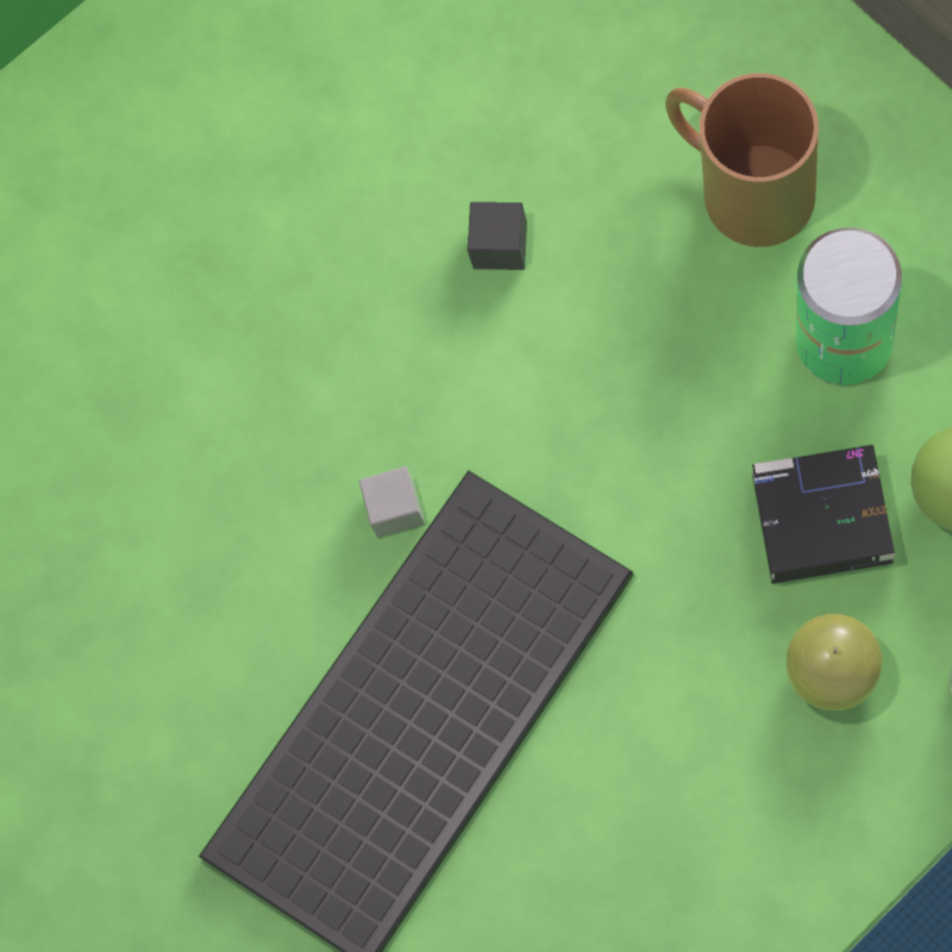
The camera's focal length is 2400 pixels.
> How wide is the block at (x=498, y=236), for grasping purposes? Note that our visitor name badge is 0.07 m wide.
0.04 m.
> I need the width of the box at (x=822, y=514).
0.08 m.
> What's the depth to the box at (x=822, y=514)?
1.56 m.
